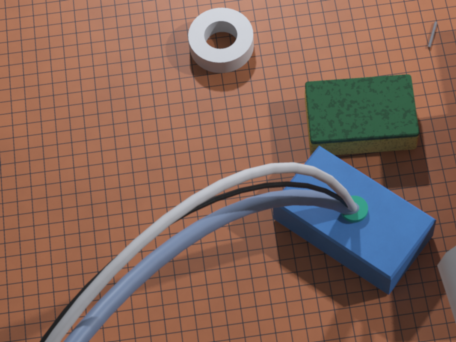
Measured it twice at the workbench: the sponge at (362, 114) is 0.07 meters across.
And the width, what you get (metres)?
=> 0.07 meters
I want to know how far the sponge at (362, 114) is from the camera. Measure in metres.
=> about 1.21 meters
